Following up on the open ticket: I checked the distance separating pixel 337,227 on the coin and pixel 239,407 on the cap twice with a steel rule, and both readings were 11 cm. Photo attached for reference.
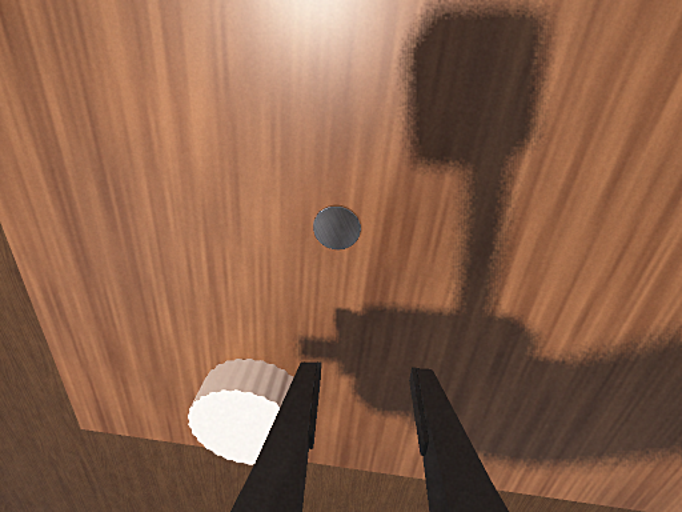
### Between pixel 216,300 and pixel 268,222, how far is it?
5.5 cm

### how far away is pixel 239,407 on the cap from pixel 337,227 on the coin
11 cm

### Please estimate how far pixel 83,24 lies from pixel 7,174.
8 cm

